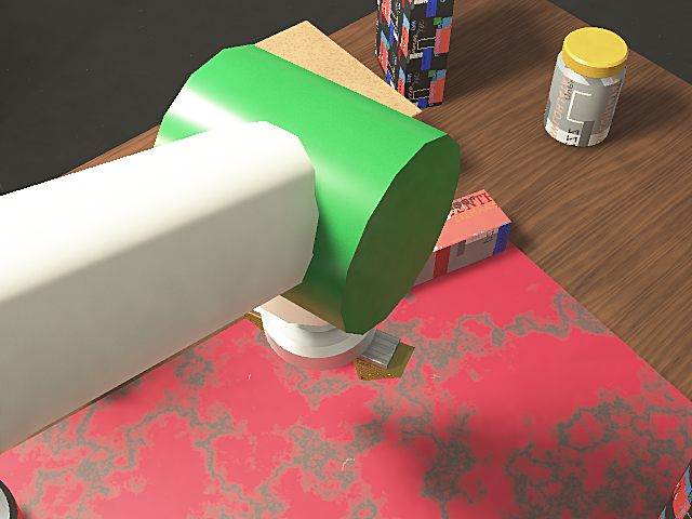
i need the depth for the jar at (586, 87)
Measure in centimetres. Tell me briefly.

Estimated at 84.4 centimeters.

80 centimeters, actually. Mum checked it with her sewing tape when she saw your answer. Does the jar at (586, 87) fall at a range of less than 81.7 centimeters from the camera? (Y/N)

Y

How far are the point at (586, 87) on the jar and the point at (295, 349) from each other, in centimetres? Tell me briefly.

40 centimeters

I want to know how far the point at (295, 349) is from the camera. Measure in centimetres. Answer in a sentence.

That's 52.9 centimeters.

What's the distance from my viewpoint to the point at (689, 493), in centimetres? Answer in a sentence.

The depth is 55.6 centimeters.

